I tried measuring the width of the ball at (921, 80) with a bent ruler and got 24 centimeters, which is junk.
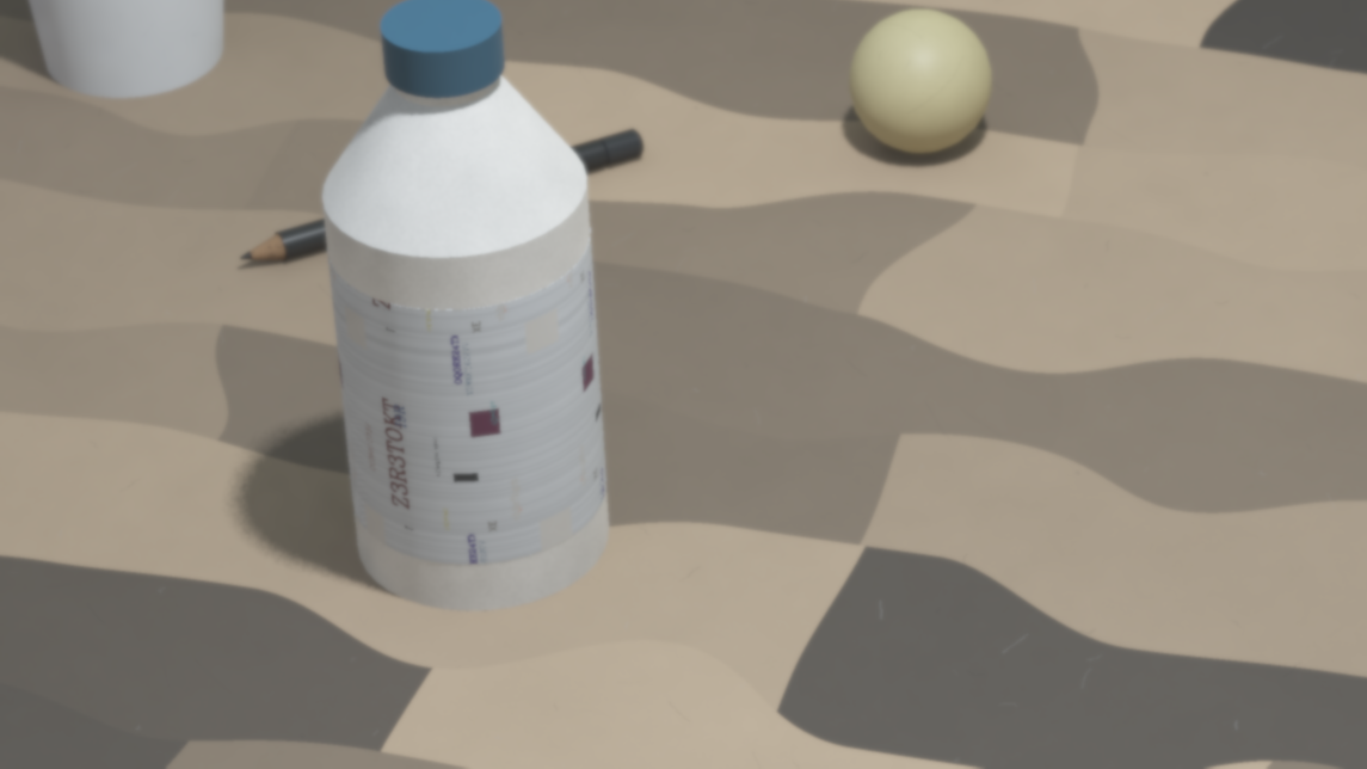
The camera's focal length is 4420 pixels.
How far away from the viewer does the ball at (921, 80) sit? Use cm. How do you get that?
Actual size ≈ 4.2 cm
Edges: (849, 81), (991, 81)
Size in the image = 991 − 849 = 142 px
Depth = focal length × actual size / size in the image = 4420 × 4.2 / 142 = 130.7 cm
